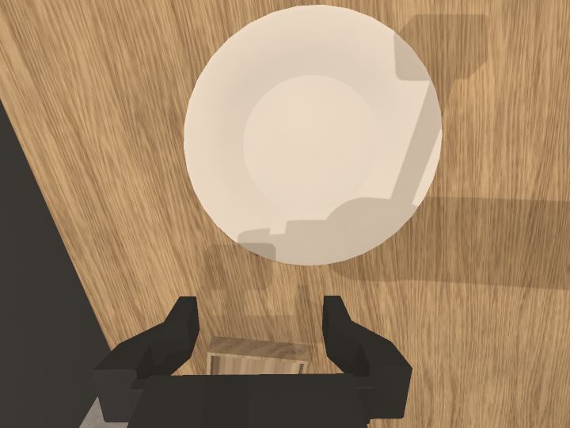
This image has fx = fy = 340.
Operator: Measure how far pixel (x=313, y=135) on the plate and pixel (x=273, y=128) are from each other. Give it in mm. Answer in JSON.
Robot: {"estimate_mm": 30}
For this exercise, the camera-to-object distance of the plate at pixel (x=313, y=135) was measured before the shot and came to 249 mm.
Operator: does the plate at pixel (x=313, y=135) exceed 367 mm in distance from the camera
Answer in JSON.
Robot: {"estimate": false}
